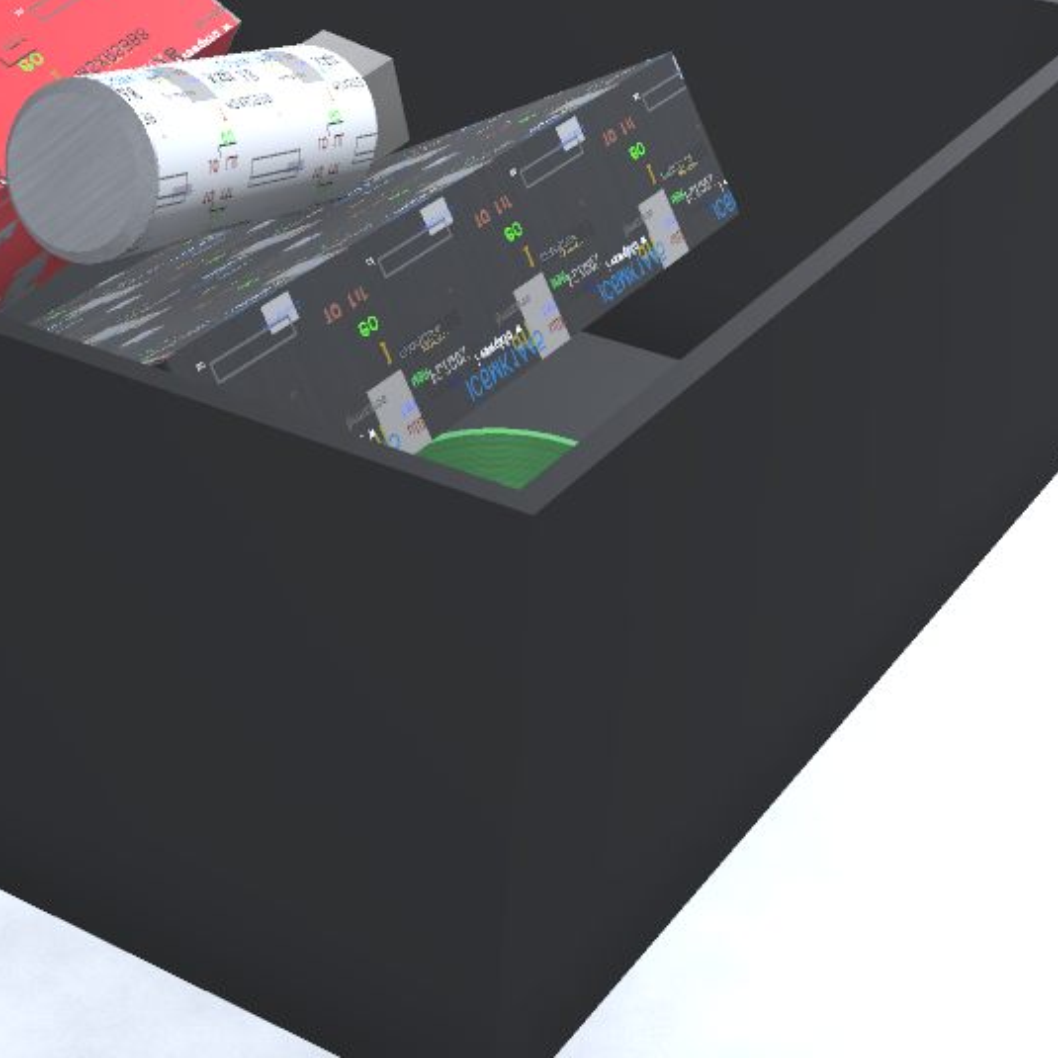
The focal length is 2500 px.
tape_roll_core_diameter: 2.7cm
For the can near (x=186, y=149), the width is 5.1cm.
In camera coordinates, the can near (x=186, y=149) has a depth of 70.5cm.
